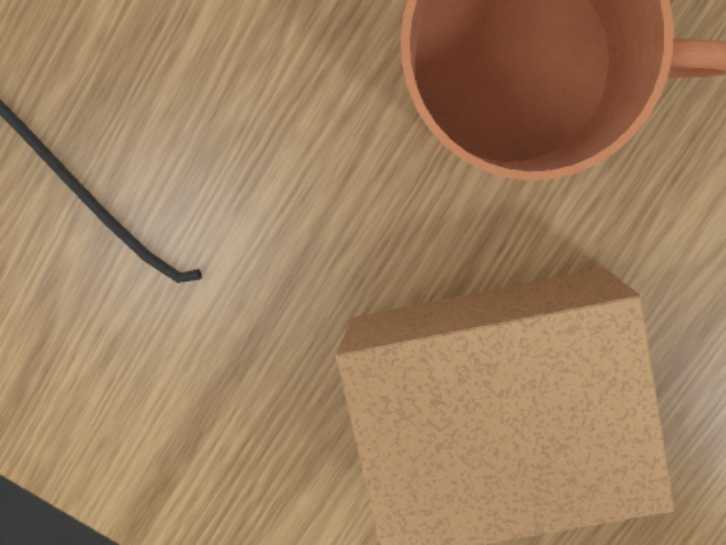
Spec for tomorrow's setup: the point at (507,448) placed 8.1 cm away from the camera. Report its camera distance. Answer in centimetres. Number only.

31

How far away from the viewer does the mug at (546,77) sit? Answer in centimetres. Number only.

34.2

